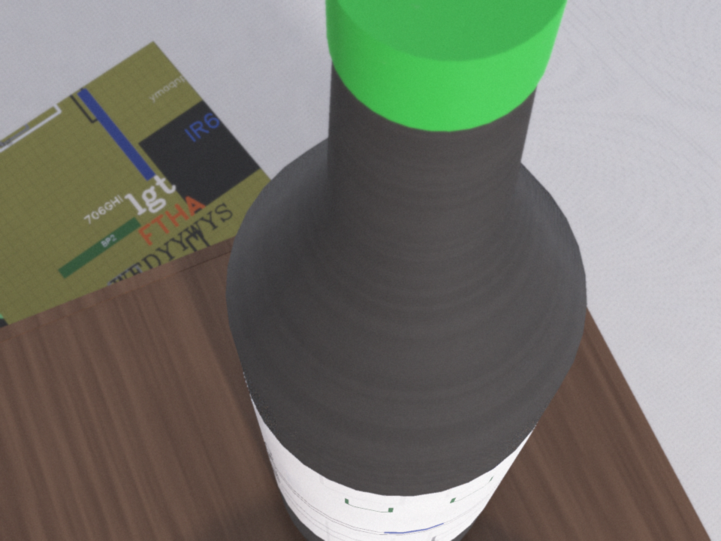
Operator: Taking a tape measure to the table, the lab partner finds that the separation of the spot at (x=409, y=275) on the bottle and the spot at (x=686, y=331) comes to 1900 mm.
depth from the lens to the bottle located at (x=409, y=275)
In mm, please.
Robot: 196 mm
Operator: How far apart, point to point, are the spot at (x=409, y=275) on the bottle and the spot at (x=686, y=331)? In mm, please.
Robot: 1900 mm
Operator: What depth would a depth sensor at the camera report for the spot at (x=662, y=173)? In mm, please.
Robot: 2118 mm
